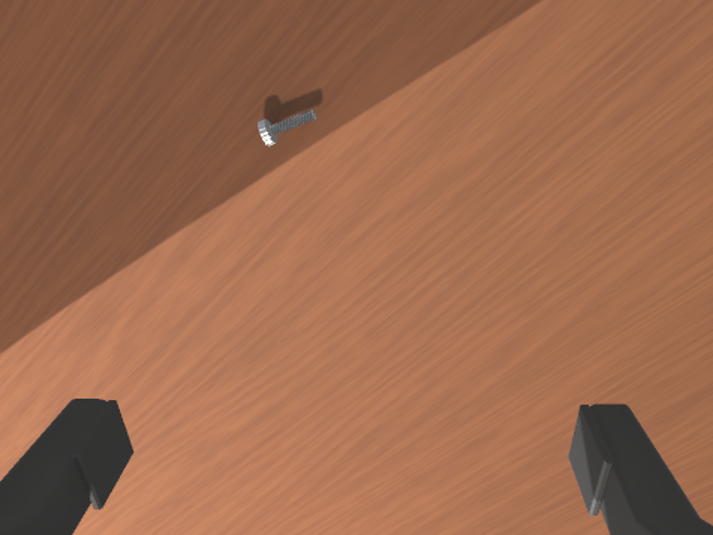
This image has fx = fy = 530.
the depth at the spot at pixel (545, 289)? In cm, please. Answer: about 29 centimetres
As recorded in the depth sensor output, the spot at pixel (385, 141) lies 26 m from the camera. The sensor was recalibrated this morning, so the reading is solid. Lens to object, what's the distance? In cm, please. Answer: About 26 centimetres, going by the photo. Is 26 m a typo?
